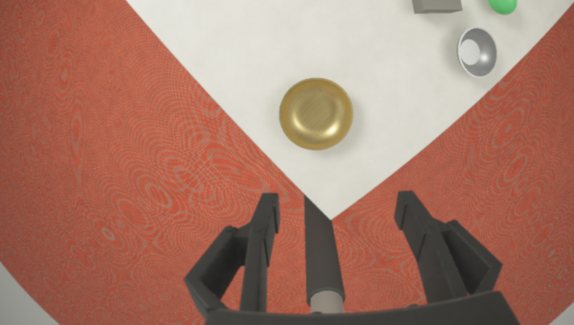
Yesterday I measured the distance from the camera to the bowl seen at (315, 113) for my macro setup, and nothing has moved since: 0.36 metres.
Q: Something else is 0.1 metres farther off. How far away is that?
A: 0.46 metres
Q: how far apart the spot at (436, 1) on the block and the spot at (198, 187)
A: 1.064 metres
